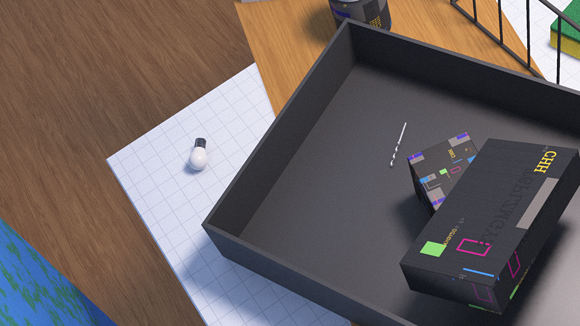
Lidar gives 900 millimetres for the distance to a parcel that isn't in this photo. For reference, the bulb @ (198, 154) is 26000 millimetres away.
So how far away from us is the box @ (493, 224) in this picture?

767 millimetres

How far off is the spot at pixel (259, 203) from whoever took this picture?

968 millimetres

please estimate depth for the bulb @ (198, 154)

26000 millimetres can't be right. It looks like about 1009 millimetres.

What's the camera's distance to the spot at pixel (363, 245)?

913 millimetres

